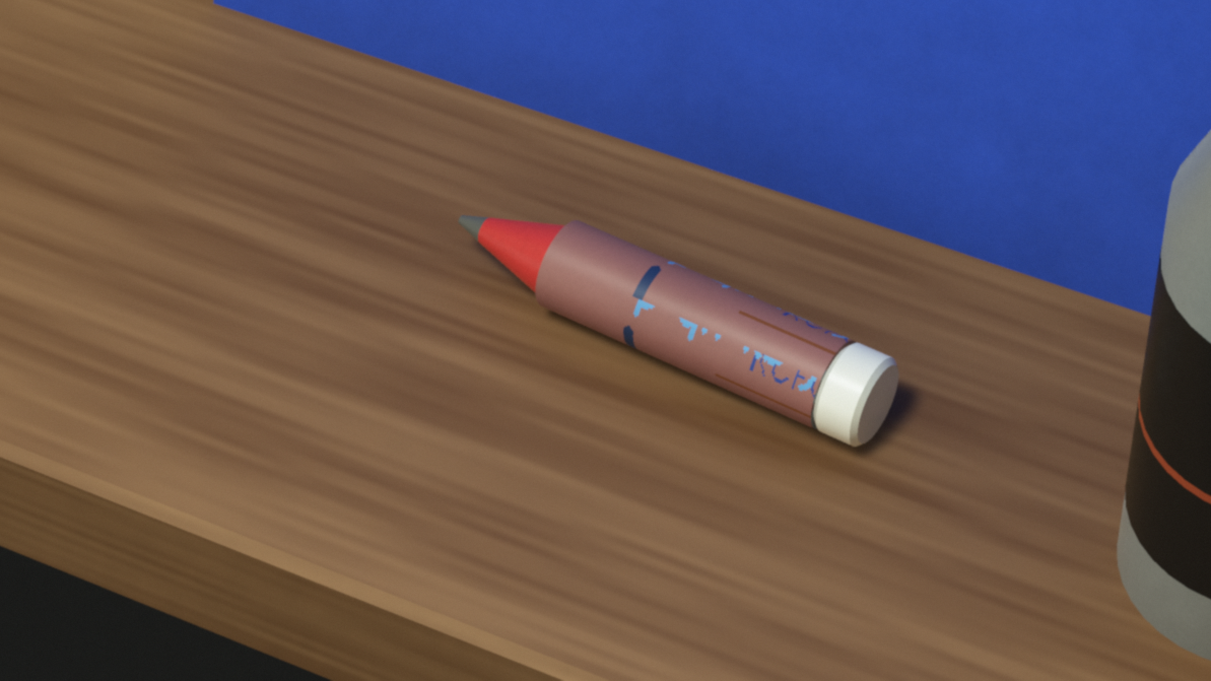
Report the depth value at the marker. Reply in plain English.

I'd say 0.647 m.

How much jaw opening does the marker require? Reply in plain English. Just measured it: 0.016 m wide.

0.016 m

